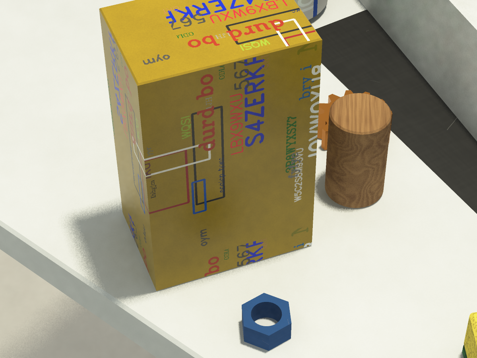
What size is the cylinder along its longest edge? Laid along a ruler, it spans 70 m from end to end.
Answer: That 70 m doesn't fit this picture. I'd estimate 70 mm.
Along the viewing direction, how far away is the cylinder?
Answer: 668 mm
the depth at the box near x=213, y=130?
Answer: 589 mm
